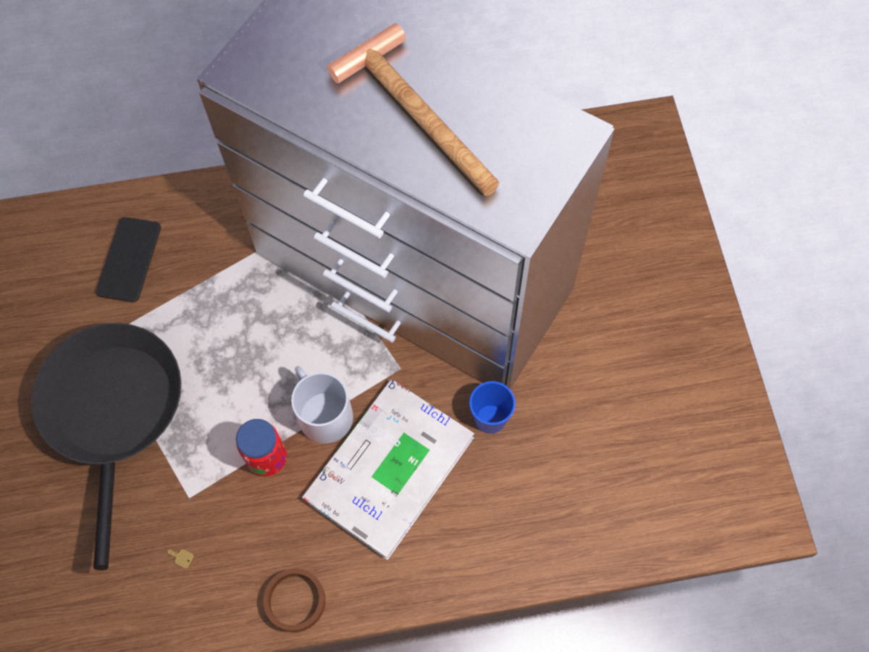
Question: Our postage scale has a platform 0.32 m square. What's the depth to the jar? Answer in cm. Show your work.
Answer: Real span ≈ 6.2 cm
Edges: (242, 457), (279, 438)
Apparent span = √((279 − 242)² + (457 − 438)²) = 42 px
Focal length ≈ 1070 px
Depth = focal length × real span / apparent span = 1070 × 6.2 / 42 = 158.0 cm
